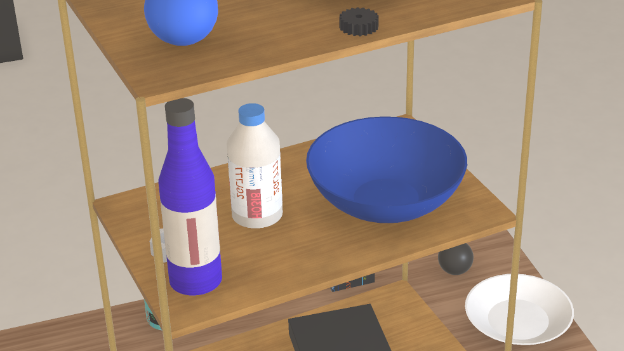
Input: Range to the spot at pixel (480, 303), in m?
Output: around 1.82 m
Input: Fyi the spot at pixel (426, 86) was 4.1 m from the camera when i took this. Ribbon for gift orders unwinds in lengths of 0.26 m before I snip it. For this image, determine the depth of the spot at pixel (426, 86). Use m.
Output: 4.1 m
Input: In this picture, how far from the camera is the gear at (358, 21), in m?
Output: around 1.26 m
